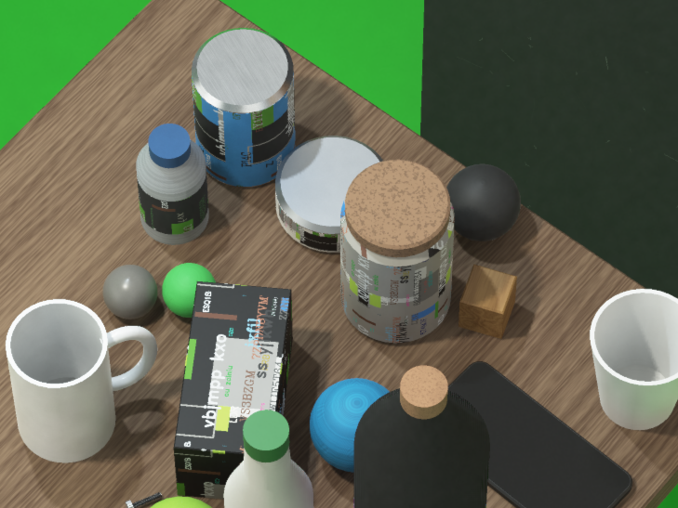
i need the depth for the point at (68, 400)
2.67 m
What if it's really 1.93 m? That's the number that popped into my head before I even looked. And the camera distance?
2.67 m
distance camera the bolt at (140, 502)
2.73 m
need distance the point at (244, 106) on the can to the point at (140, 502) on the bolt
0.29 m
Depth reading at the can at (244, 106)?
2.77 m
